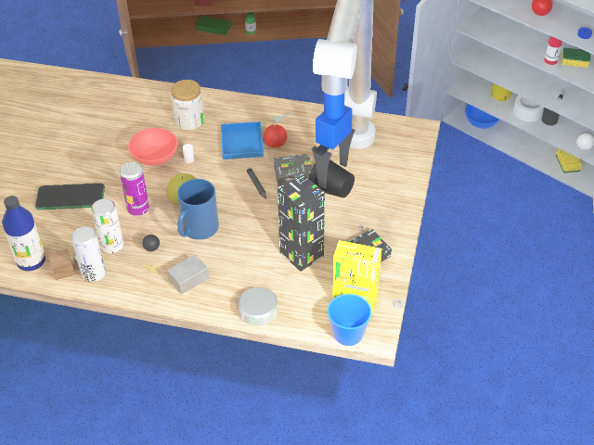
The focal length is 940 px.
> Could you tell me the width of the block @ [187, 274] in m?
0.08
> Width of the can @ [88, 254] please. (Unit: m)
0.05
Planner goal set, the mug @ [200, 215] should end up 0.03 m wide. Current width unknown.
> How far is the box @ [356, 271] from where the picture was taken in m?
1.94
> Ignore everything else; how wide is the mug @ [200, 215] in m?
0.08
